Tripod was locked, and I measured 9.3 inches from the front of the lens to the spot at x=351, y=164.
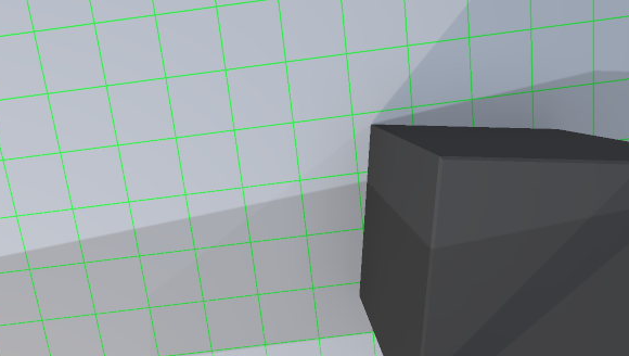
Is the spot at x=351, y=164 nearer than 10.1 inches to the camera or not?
Yes
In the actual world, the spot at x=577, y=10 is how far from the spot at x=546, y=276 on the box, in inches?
5.6
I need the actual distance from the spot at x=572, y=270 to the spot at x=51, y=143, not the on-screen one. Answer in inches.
8.4
